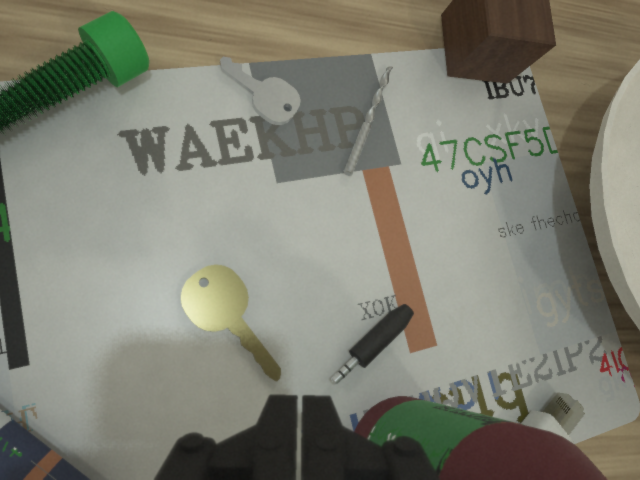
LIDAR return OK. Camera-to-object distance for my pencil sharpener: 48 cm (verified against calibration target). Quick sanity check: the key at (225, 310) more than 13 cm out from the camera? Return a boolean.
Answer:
true
